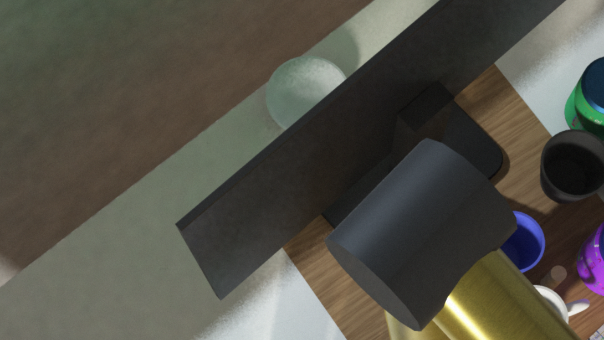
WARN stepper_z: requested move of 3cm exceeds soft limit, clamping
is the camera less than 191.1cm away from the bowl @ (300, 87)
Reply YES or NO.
YES.
